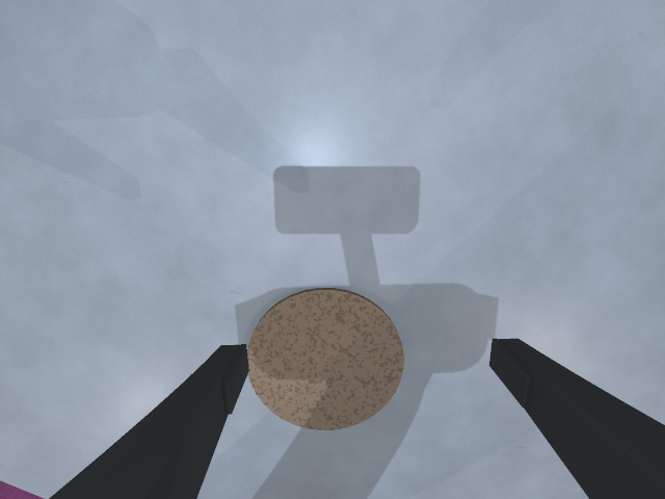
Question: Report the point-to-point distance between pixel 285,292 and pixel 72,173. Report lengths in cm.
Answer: Straight line: 14 centimeters.

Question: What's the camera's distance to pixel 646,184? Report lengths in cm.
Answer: Depth: 18.5 centimeters.

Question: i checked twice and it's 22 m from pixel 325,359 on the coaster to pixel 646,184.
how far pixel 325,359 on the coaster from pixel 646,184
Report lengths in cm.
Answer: Roughly 22.1 centimeters. The 22 m figure must have the wrong number or unit.

